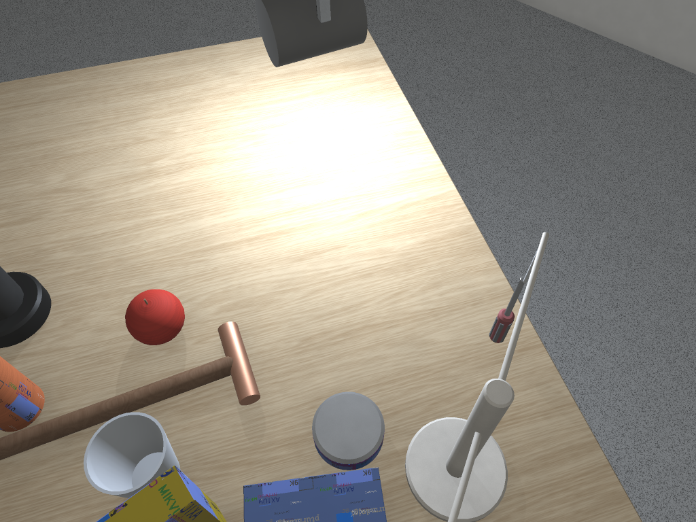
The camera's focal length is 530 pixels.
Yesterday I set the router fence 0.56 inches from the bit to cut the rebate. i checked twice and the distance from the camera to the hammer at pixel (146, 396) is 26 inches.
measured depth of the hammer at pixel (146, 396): 26 inches
